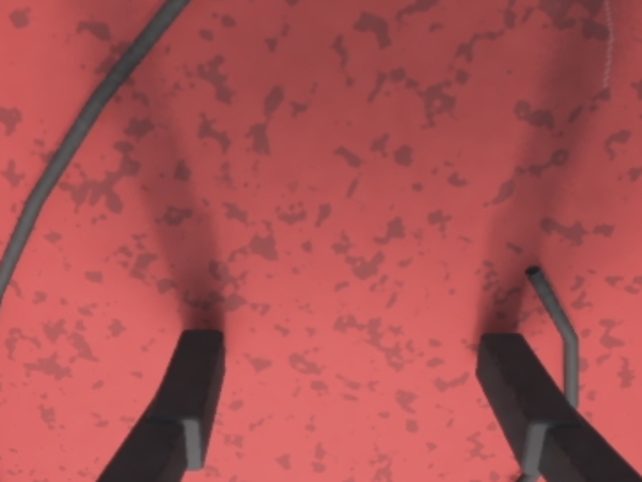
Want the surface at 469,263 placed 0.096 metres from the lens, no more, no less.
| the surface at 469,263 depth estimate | 0.126 metres |
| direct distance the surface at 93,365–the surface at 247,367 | 0.04 metres |
